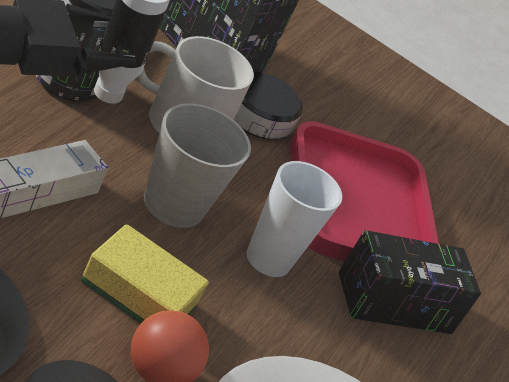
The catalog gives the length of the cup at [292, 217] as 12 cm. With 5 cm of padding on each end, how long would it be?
22 cm
